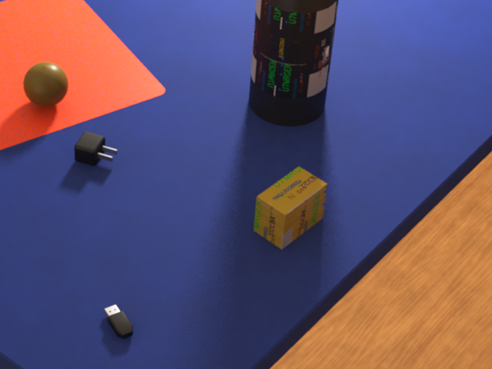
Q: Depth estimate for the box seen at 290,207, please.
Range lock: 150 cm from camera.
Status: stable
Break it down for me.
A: Distance = 150.0 cm (your figure)
No estimate is needed, so the answer is 150.0 cm.
